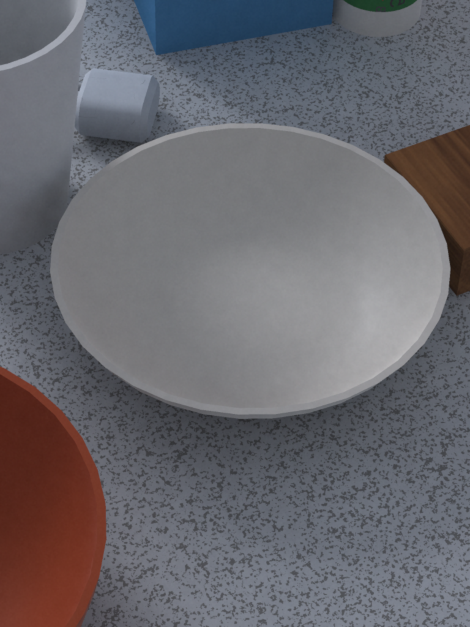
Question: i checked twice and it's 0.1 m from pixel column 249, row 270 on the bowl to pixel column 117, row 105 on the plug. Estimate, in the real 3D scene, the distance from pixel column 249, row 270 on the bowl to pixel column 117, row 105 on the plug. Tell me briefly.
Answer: No need to estimate: it's 0.1 m.

